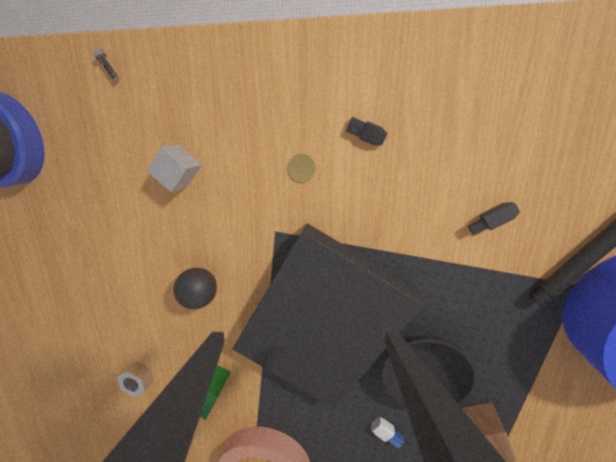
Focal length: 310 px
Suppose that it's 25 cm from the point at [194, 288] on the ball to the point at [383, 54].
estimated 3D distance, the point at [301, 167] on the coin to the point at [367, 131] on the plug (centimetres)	6
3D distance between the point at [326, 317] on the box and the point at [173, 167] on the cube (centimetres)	18
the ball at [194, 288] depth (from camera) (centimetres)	28
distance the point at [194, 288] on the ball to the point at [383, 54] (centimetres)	25
